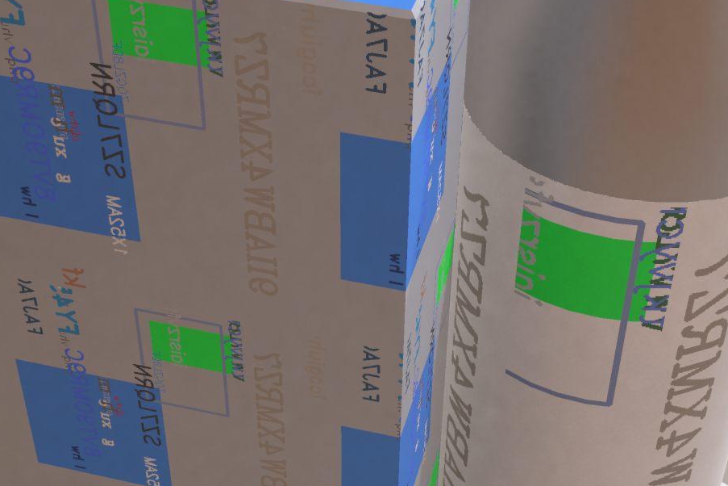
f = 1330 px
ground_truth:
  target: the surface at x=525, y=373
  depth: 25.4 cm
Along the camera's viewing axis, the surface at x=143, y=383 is 21.4 cm out.
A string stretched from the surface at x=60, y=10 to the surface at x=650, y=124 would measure 9.4 cm.
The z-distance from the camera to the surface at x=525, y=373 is 25.4 cm.
